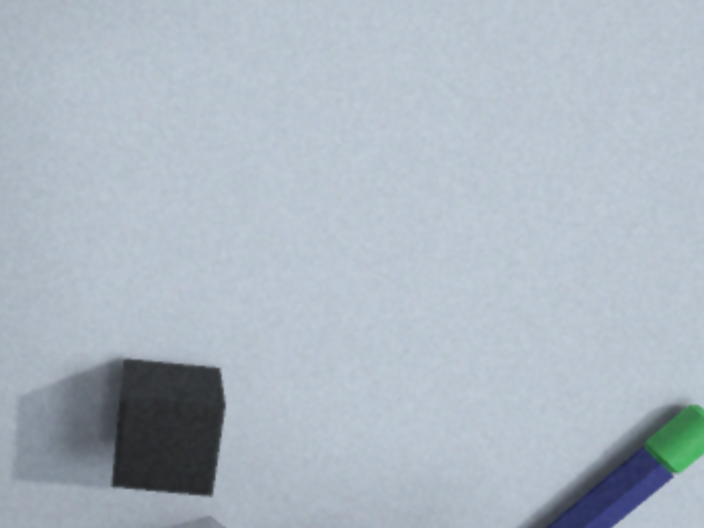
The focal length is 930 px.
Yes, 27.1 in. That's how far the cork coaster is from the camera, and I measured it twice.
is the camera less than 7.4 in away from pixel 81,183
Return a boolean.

True

